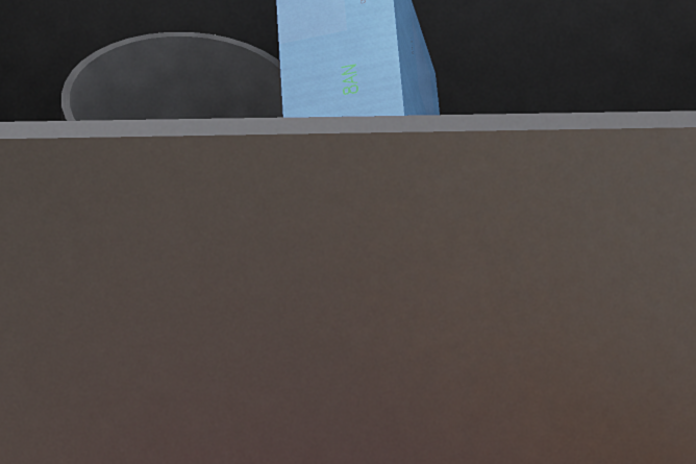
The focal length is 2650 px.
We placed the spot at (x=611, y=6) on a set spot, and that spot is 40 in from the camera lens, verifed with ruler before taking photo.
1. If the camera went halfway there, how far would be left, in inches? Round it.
20 in
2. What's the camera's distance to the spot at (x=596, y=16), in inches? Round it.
40 in
